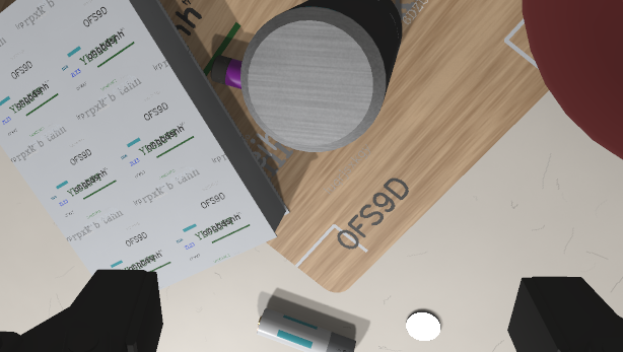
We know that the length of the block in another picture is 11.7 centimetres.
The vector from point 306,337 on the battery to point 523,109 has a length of 19.8 centimetres.
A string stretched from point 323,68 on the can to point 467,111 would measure 15.5 centimetres.
